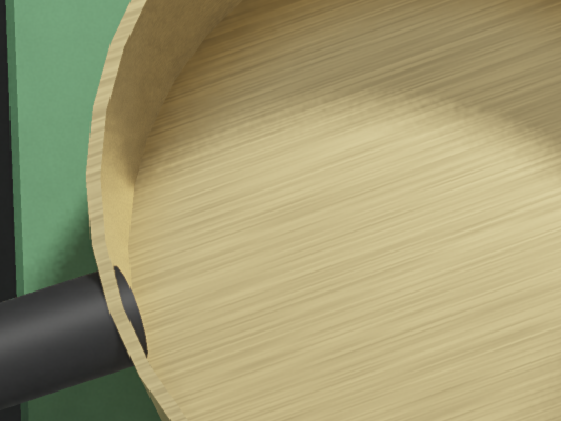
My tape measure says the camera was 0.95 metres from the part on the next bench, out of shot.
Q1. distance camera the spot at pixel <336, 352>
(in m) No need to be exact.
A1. about 0.88 metres

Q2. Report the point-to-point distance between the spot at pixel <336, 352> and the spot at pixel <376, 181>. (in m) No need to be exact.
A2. about 0.04 metres

